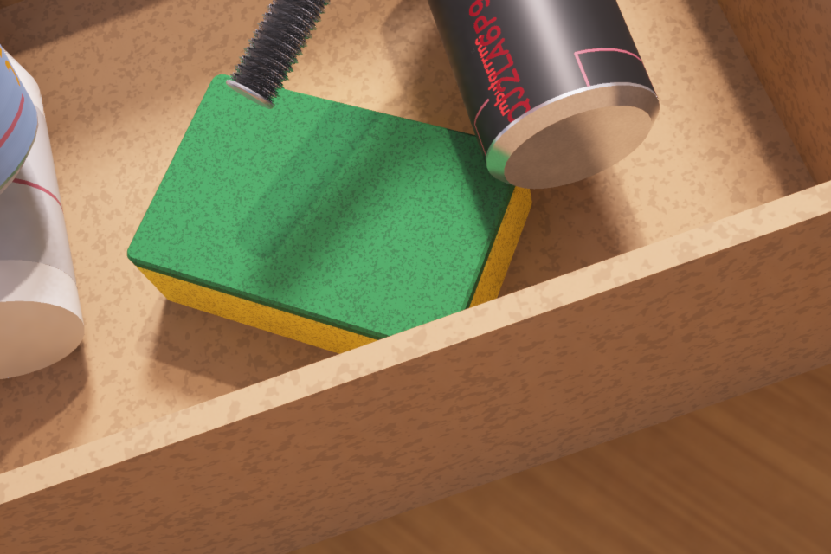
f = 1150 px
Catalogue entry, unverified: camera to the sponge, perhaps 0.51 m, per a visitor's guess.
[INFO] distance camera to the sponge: 0.363 m
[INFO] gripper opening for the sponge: 0.08 m
